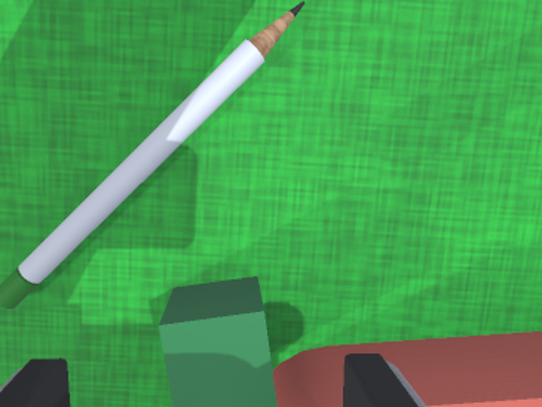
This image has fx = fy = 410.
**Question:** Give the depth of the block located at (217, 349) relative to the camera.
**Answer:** 115 millimeters

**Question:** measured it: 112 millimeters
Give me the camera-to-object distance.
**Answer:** 112 millimeters

